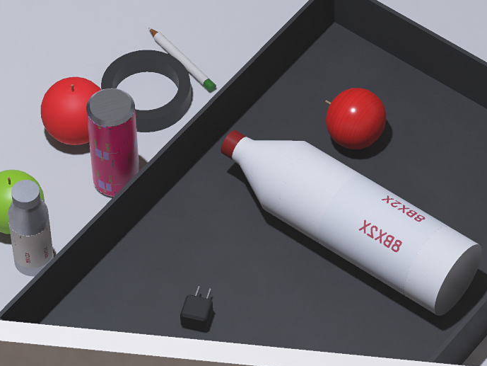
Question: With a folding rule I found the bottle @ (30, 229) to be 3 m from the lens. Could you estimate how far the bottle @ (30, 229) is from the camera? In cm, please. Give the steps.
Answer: Distance from the camera ≈ 300.0 cm (given)
Answer: 300.0 cm
